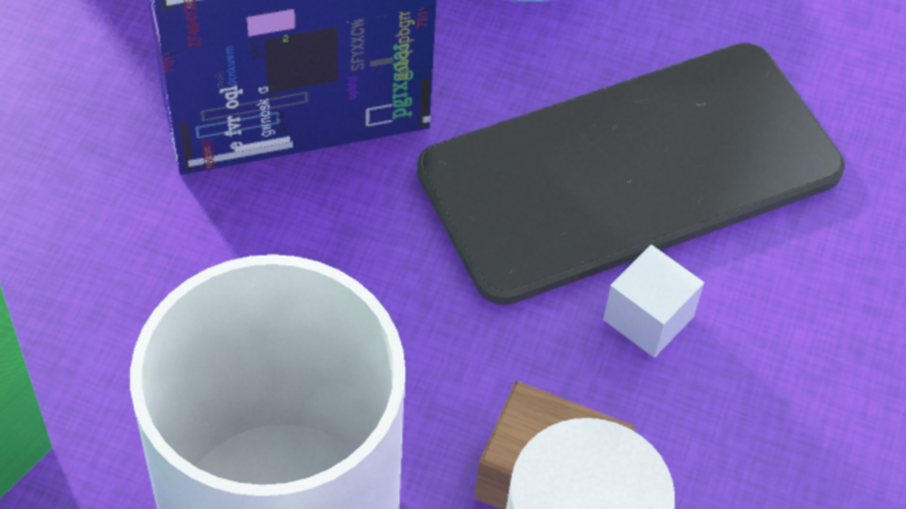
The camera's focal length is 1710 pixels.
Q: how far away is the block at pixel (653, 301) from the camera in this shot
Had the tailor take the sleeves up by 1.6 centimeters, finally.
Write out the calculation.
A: Real span ~ 2.8 cm
Opposite edges: (621, 276), (685, 324)
Span in the image = sqrt((685 - 621)**2 + (324 - 276)**2) = 80 px
Distance = focal length * real span / span in the image = 1710 * 2.8 / 80 = 59.9 cm
